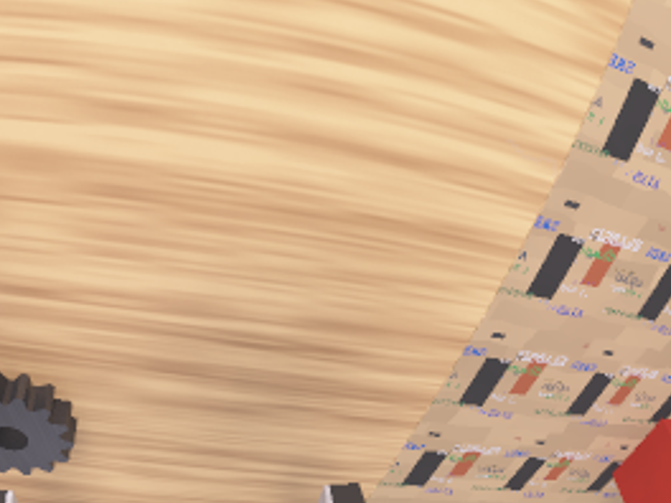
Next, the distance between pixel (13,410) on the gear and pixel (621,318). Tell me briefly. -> Approximately 132.1 cm.
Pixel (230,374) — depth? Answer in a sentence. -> It's 14.2 cm away.
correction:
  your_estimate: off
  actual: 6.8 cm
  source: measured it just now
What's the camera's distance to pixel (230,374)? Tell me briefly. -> Depth: 6.8 cm.
